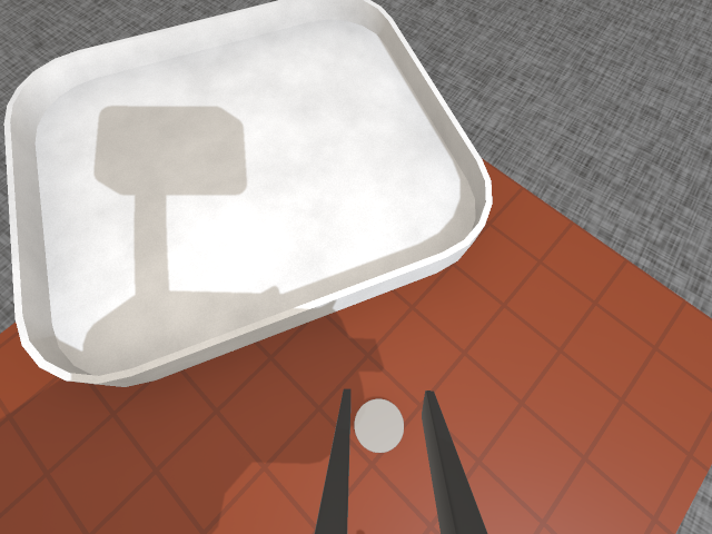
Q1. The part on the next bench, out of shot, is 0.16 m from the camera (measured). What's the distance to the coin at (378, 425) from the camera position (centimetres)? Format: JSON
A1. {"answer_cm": 17.5}

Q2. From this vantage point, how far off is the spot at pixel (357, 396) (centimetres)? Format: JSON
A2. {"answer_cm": 18.2}

